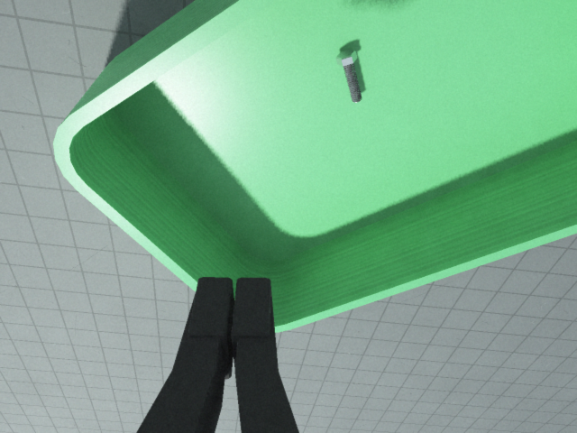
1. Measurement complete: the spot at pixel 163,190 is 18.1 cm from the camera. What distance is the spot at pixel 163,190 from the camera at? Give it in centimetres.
18.1 cm, going by the figure you gave.
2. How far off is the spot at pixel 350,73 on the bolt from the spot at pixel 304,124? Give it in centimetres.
I get 2.8 cm.
